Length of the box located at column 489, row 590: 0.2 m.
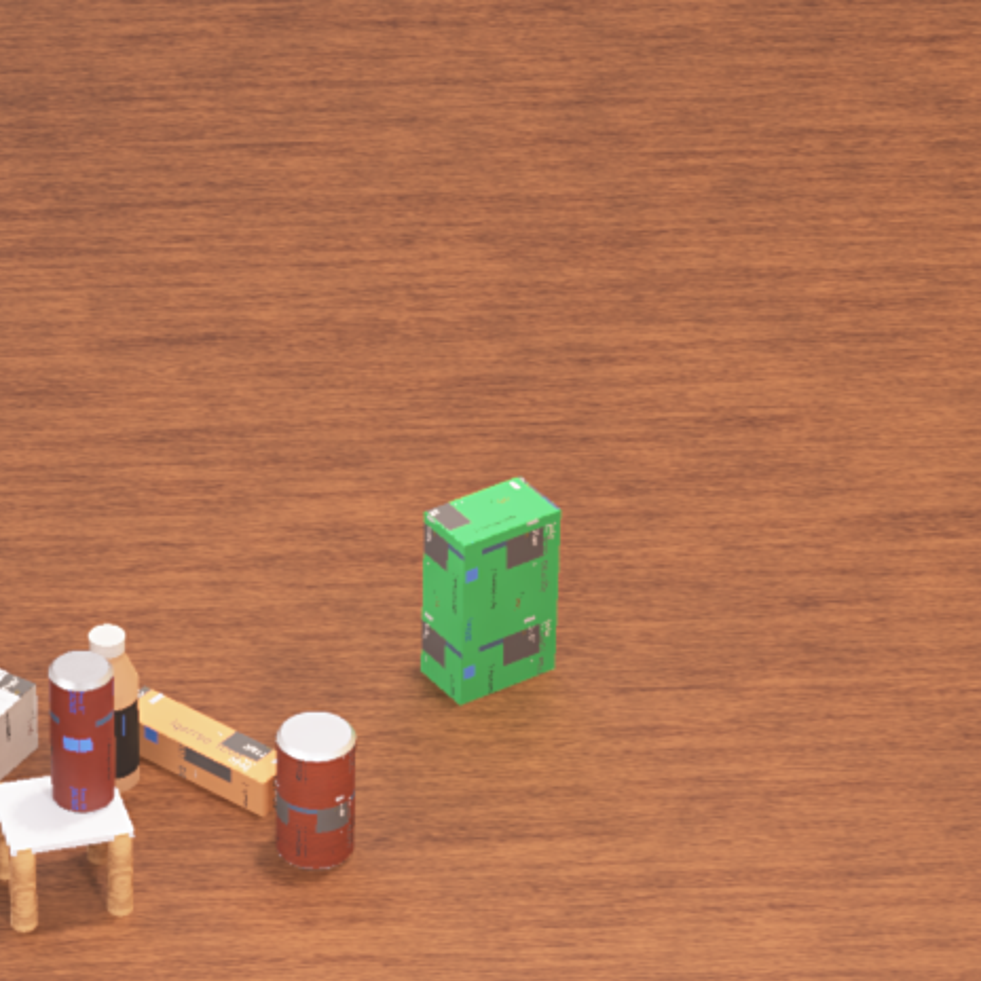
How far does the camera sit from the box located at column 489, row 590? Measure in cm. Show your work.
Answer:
Actual size = 20.0 cm (as stated)
Endpoints: (488, 695), (492, 488)
Size in pixels = sqrt((492 - 488)^2 + (695 - 488)^2) = 207 px
Focal length: about 5630 px
Distance = focal length * actual size / size in pixels = 5630 * 20.0 / 207 = 544.0 cm
